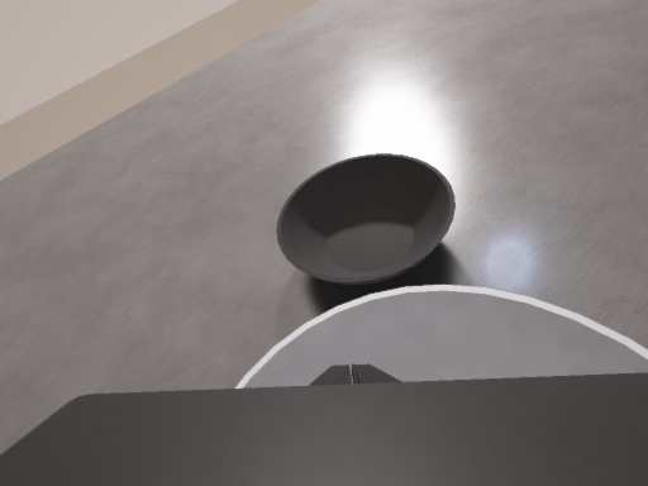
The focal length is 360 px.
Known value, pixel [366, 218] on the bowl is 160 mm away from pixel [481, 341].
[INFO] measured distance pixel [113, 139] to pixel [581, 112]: 667 mm
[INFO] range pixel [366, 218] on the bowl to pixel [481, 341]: 160 mm
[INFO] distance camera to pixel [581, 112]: 342 mm
